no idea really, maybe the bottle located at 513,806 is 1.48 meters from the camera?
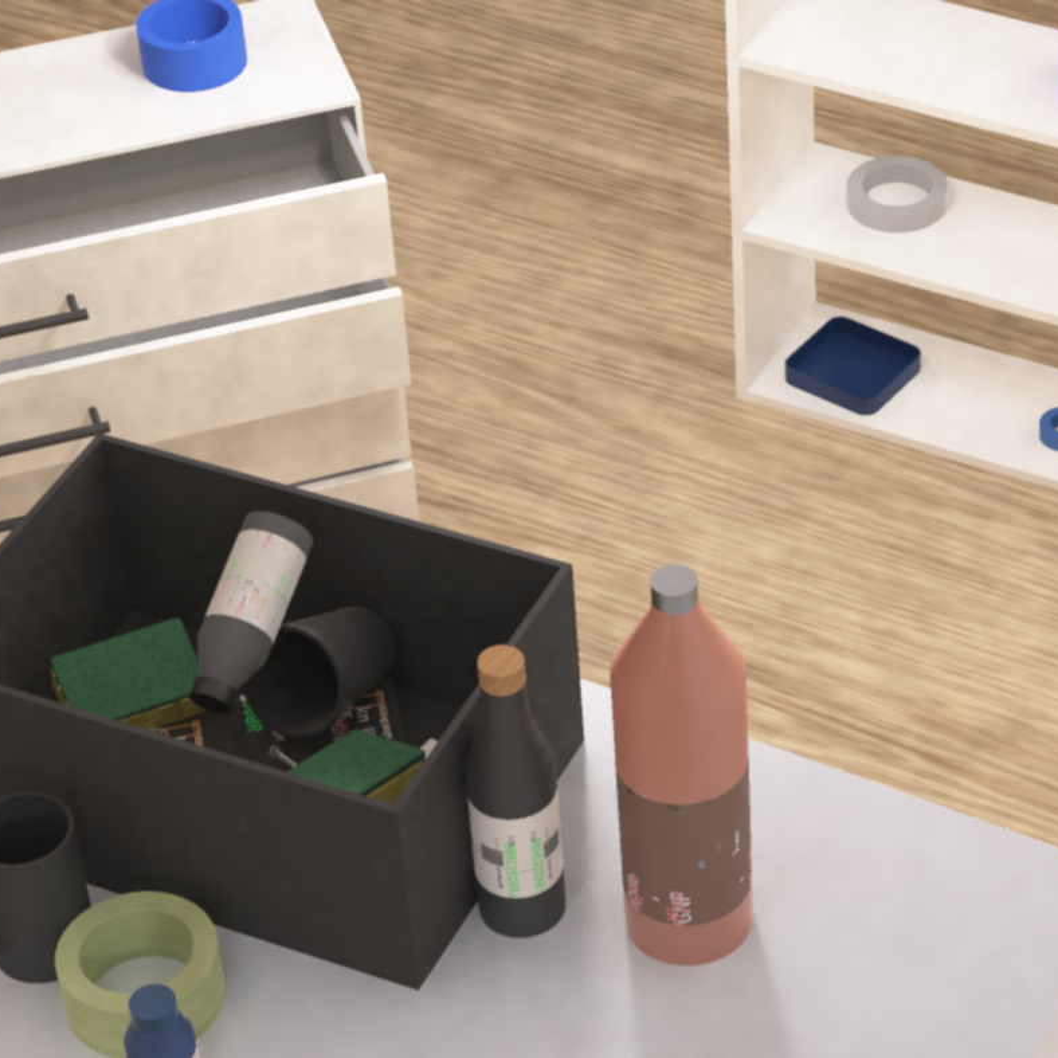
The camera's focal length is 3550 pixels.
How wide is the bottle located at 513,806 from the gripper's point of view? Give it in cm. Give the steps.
Distance from the camera ≈ 234.7 cm
Endpoints: (467, 795), (556, 788)
Size in pixels = sqrt((556 - 467)^2 + (795 - 788)^2) = 89 px
Real size = distance from the camera * size in pixels / focal length = 234.7 * 89 / 3550 = 5.9 cm
